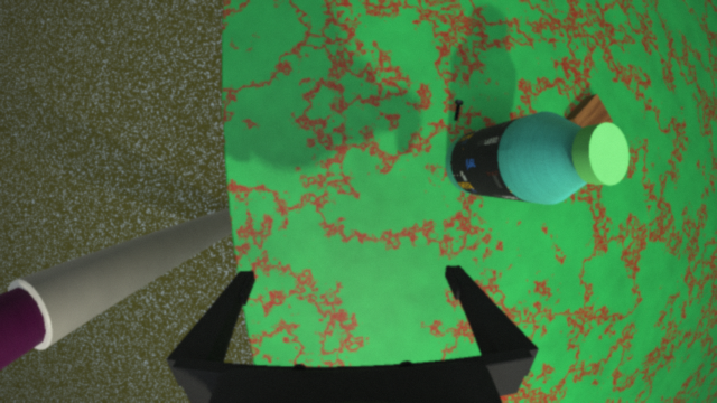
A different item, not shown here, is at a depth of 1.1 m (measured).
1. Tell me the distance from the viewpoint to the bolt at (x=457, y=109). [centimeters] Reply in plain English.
The camera sees the bolt at (x=457, y=109) at a depth of 29.5 cm.
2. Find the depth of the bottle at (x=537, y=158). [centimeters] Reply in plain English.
Measured from the camera, the bottle at (x=537, y=158) is 16.8 cm away.
